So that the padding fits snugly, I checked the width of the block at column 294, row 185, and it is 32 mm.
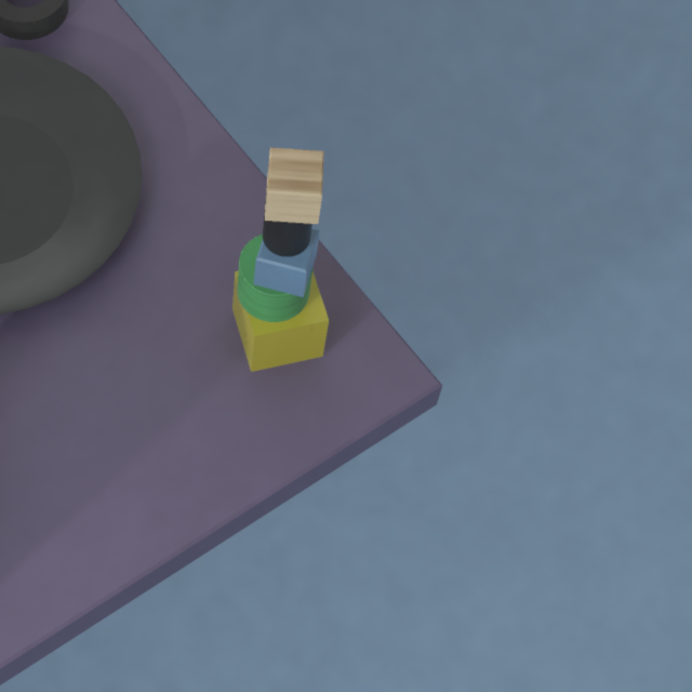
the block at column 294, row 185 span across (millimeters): 32
